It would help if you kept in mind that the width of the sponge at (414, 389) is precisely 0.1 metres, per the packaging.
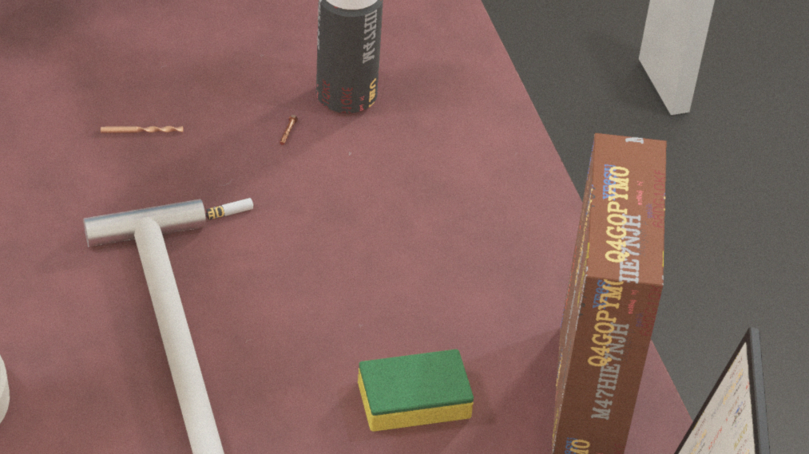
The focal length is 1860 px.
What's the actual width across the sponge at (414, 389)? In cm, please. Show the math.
True size = 10.0 cm (given)
There's nothing to calculate: the width is 10.0 cm.
